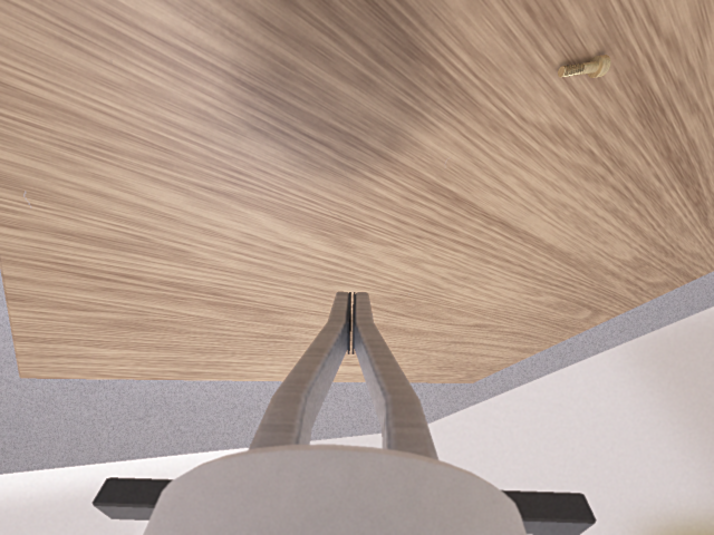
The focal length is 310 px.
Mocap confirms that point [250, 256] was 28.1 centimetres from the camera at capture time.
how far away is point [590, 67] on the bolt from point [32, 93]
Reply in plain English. The 3D distance between point [590, 67] on the bolt and point [32, 93] comes to 31.1 centimetres.
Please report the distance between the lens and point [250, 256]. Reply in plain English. Point [250, 256] is at a depth of 28.1 centimetres.
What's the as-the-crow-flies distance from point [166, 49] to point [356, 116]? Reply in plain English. From point [166, 49] to point [356, 116] it is 10.3 centimetres.
